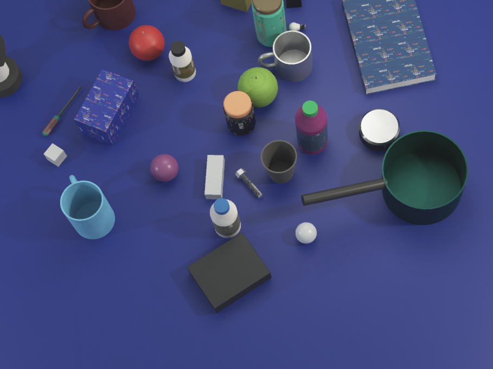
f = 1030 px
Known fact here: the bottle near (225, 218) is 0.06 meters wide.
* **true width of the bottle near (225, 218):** 0.06 meters.
